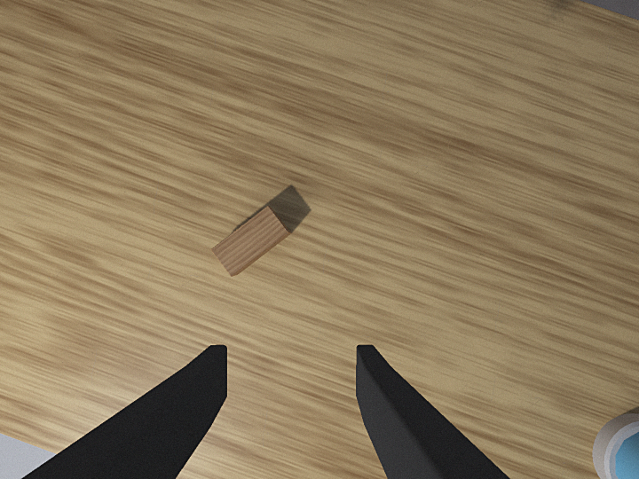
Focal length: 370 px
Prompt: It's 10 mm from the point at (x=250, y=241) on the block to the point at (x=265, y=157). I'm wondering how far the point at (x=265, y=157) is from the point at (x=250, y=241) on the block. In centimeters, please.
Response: It looks closer to 10.2 cm, so I'd double-check that 10 mm.

